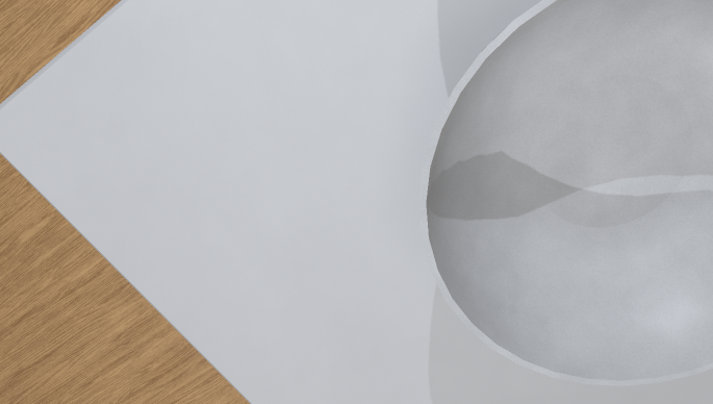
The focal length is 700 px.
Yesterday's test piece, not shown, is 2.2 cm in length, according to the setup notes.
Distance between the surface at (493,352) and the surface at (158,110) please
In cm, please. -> ~20.8 cm
